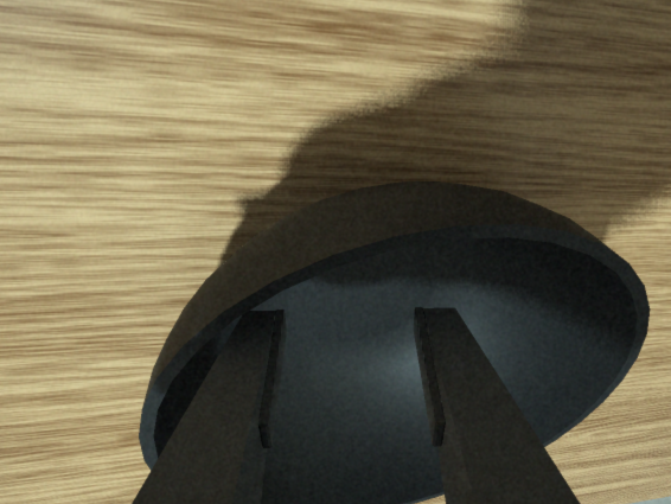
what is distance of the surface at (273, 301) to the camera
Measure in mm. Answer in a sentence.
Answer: In camera coordinates, the surface at (273, 301) has a depth of 150 mm.
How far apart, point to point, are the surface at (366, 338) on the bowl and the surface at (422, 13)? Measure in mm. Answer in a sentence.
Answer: A string stretched from the surface at (366, 338) on the bowl to the surface at (422, 13) would measure 105 mm.
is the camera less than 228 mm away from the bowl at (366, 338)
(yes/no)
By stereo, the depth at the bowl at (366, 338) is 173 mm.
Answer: yes
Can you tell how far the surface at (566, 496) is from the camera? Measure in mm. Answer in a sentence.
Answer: Seen from the camera, the surface at (566, 496) lies at a depth of 63 mm.
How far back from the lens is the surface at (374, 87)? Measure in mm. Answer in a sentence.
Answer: The surface at (374, 87) has a depth from the camera of 114 mm.
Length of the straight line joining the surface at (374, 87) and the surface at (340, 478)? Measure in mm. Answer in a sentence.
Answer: A straight line from the surface at (374, 87) to the surface at (340, 478) would be 127 mm long.
